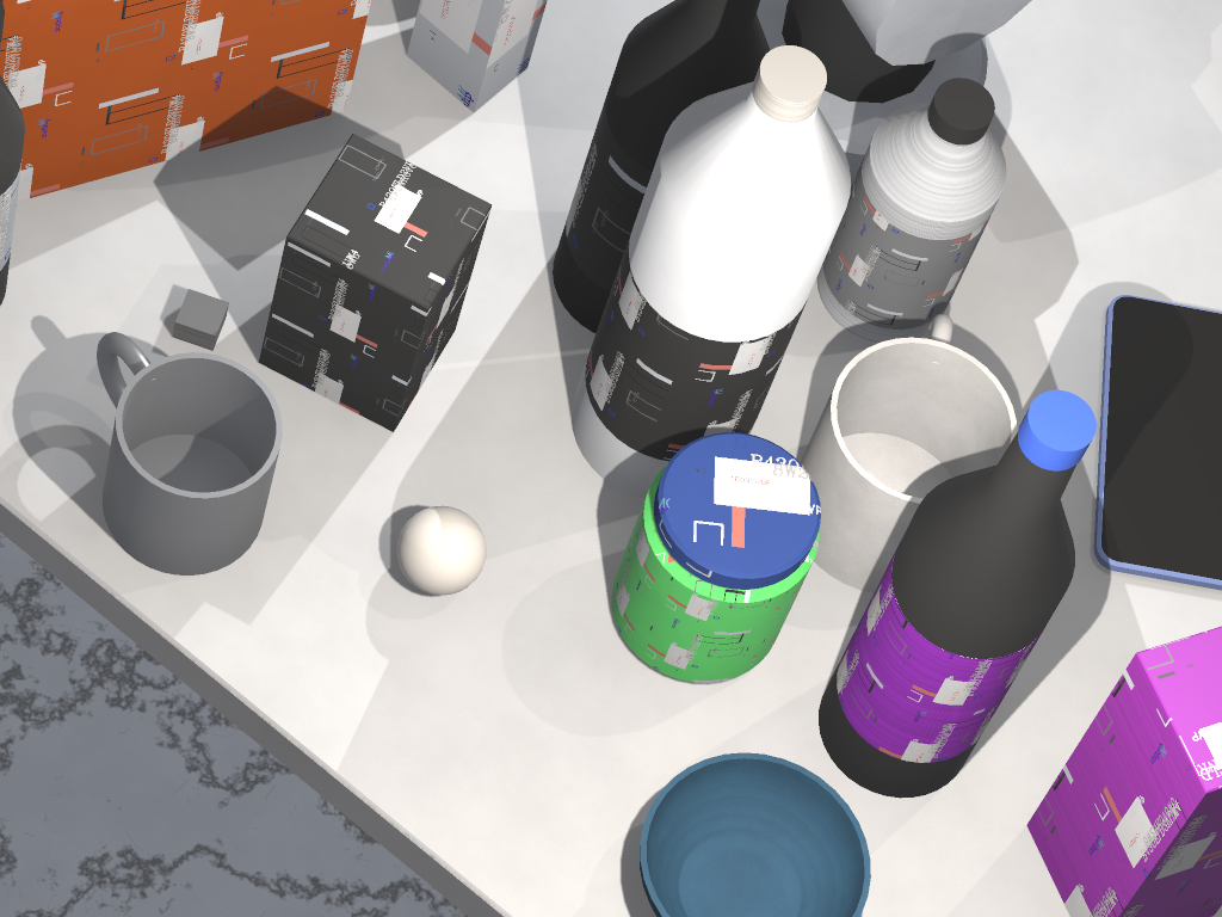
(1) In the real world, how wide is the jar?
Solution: around 0.08 meters
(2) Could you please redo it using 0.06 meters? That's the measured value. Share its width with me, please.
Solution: 0.06 meters
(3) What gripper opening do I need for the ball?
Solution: around 0.03 meters
